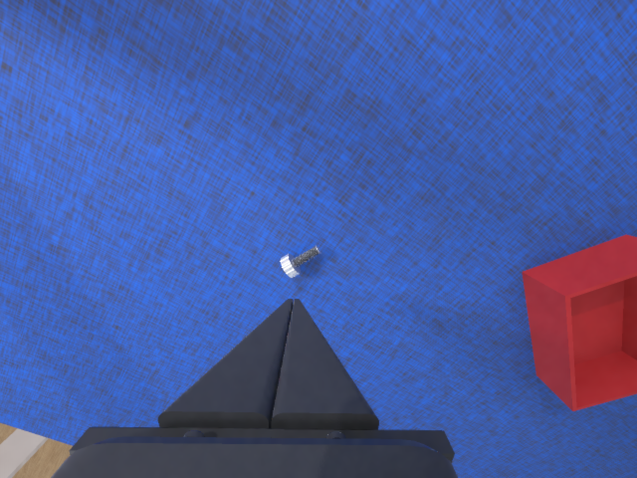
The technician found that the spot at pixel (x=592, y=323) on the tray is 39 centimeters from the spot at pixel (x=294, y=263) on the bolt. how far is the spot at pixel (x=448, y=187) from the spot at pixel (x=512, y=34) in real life 12.9 centimeters.
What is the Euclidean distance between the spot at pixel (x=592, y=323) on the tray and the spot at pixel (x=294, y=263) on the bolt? 39 centimeters.
